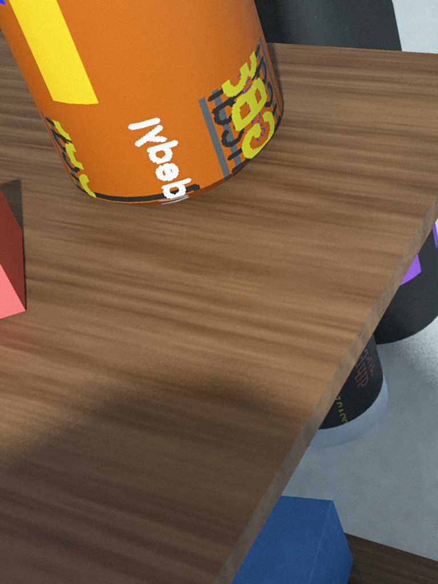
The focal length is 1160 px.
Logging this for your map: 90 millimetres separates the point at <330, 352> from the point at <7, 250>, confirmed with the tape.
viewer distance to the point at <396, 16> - 887 millimetres
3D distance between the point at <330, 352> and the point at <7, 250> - 90 millimetres
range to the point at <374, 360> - 591 millimetres
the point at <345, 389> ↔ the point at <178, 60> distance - 328 millimetres
